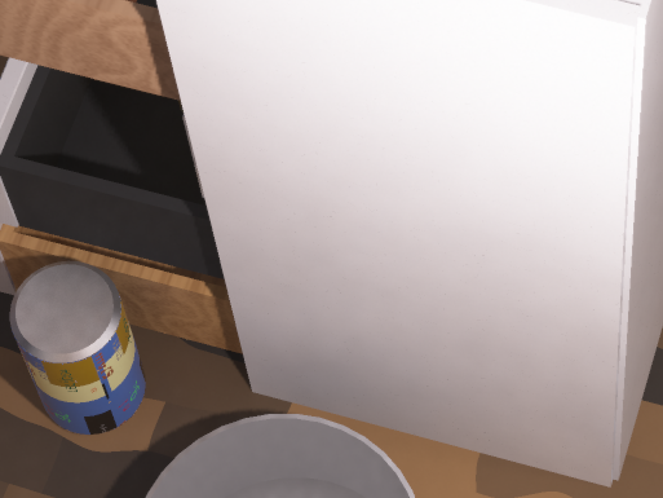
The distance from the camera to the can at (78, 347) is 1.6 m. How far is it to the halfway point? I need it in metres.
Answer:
0.8 m
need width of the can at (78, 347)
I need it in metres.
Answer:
0.06 m
